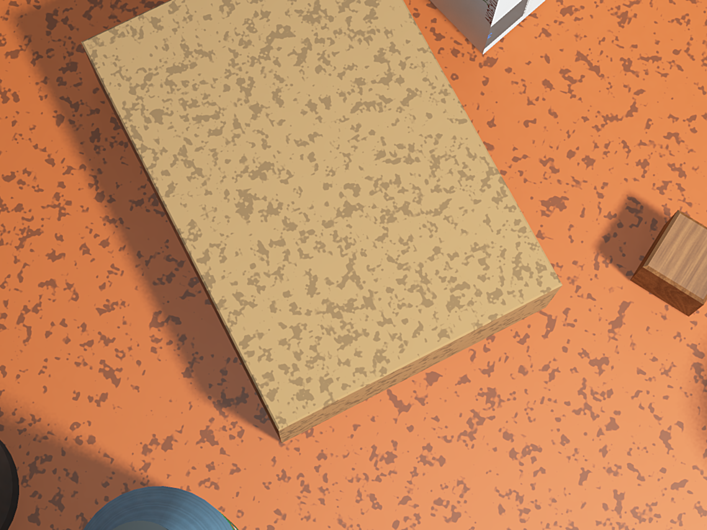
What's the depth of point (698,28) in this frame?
About 69.7 centimetres.

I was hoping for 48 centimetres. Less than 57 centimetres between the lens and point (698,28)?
No.

